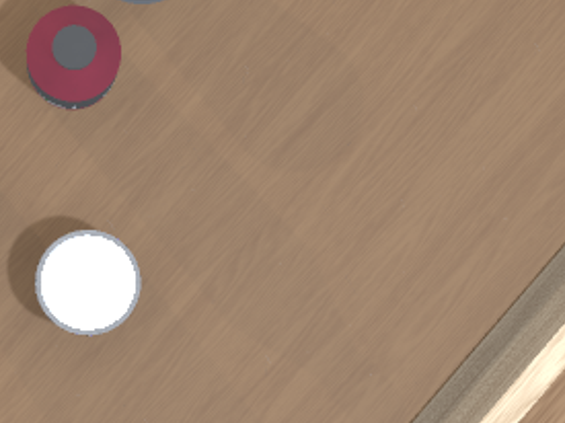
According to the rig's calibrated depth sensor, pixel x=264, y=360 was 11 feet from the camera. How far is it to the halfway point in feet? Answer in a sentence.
That comes to 5.5 feet.
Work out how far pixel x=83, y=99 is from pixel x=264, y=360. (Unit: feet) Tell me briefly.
Straight line: 1.2 feet.
